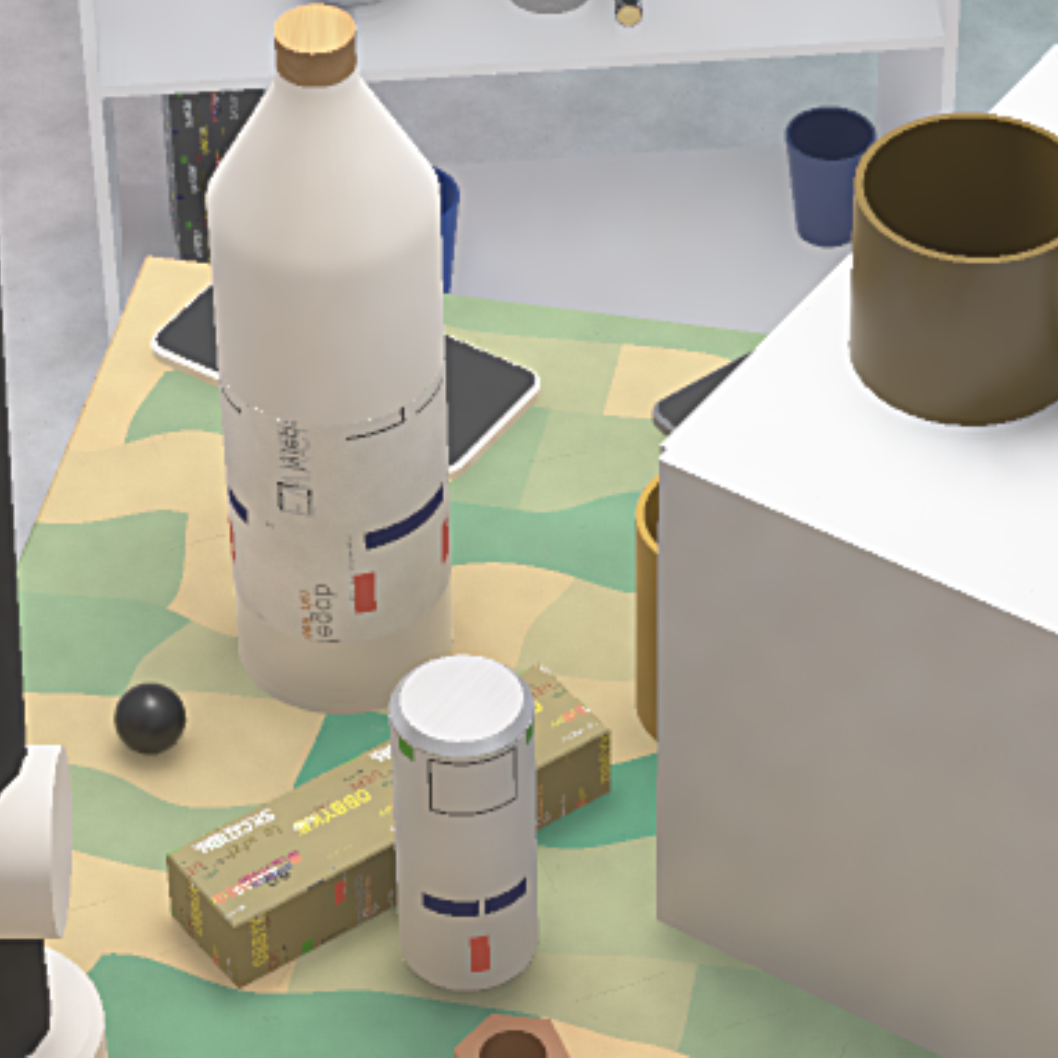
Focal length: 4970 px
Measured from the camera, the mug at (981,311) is 1.75m away.
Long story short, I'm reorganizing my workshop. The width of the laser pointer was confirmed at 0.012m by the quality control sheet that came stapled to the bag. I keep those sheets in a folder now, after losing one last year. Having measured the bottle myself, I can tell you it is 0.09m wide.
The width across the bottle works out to 0.09m.
